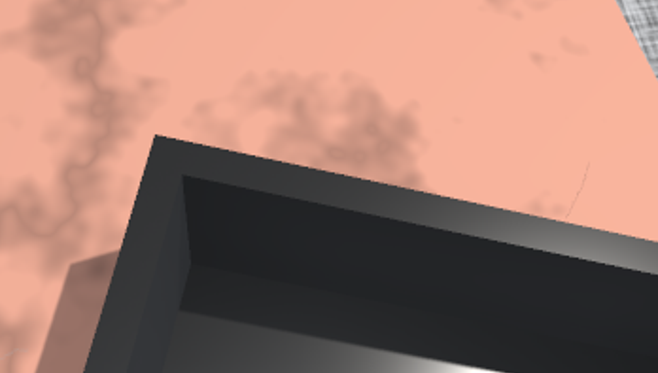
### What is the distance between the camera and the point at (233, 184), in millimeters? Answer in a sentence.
The z-distance from the camera to the point at (233, 184) is 206 mm.

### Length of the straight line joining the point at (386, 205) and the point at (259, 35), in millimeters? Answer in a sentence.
Measured point to point, the point at (386, 205) and the point at (259, 35) are 105 mm apart.

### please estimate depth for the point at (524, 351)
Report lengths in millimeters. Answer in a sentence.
Along the camera's viewing axis, the point at (524, 351) is 260 mm out.

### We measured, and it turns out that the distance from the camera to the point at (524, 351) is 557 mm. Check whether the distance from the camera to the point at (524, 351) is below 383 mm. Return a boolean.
false

